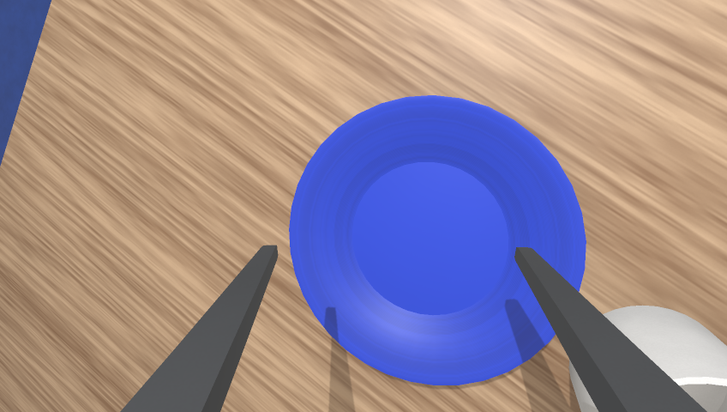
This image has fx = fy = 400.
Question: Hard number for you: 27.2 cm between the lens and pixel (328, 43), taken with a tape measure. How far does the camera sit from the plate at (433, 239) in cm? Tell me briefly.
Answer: 26.5 cm.

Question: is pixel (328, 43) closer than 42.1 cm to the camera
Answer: Yep

